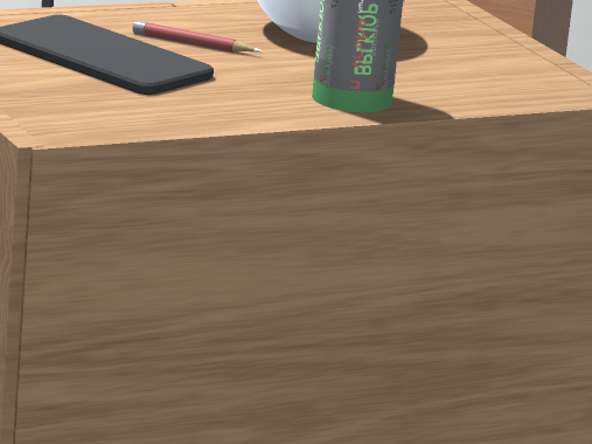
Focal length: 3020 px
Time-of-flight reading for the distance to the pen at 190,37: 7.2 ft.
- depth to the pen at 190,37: 7.2 ft
